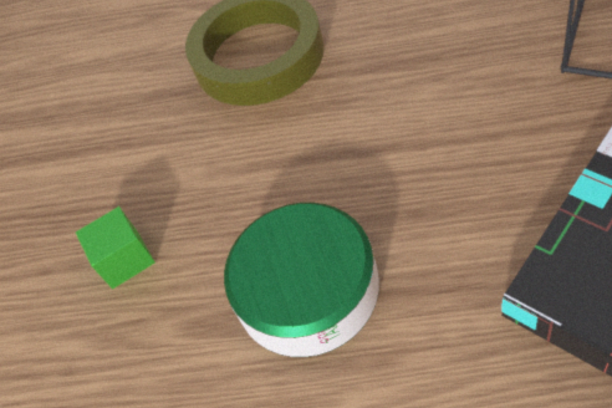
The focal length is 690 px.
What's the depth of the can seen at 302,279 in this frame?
37.4 centimetres.
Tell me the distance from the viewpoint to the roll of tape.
48.9 centimetres.
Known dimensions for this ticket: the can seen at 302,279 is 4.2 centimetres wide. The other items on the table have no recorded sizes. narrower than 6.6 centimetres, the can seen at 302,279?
Yes.
